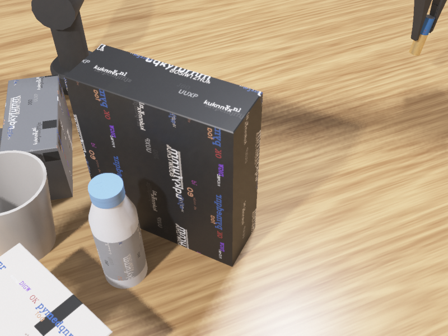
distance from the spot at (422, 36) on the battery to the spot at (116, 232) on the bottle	0.45 m.
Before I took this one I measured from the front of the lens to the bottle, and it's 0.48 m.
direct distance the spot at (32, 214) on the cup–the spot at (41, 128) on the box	0.12 m.
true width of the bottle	0.04 m.
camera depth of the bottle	0.48 m.
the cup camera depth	0.51 m.
